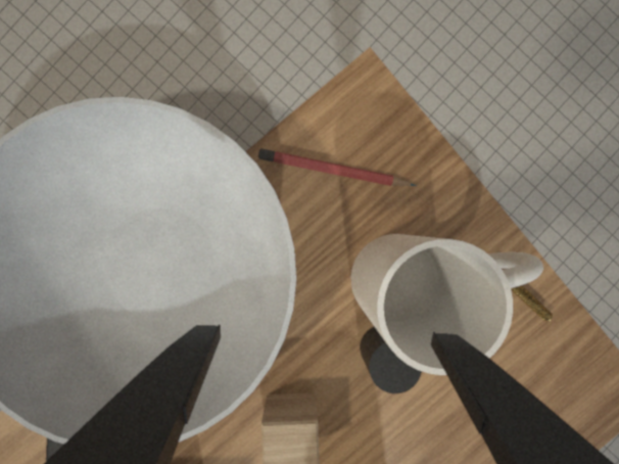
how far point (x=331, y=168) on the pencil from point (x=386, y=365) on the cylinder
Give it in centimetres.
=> 13.5 centimeters
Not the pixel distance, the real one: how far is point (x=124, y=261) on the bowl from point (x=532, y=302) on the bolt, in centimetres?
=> 29.1 centimeters
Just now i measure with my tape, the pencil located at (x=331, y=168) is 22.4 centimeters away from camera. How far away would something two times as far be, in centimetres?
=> 44.8 centimeters
